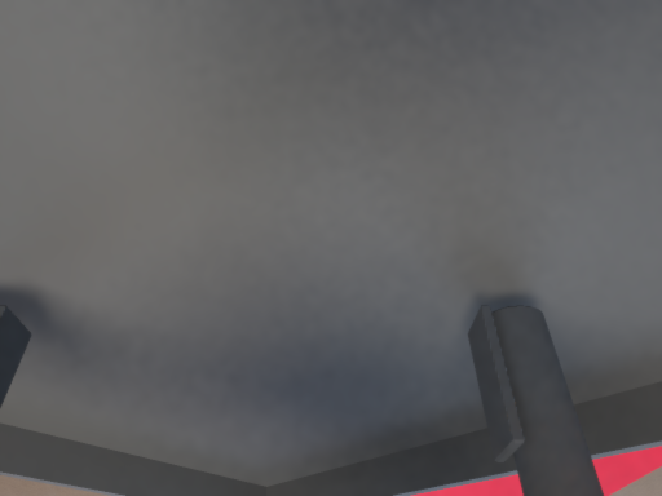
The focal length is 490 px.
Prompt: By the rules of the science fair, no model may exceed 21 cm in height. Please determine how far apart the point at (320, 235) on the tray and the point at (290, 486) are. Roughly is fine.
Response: around 19 cm

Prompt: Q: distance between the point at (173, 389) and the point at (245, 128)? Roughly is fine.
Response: around 11 cm

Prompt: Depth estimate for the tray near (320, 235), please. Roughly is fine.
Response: around 10 cm

